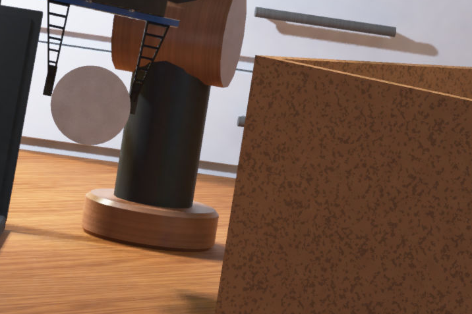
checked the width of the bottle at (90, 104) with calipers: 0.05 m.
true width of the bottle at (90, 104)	0.05 m
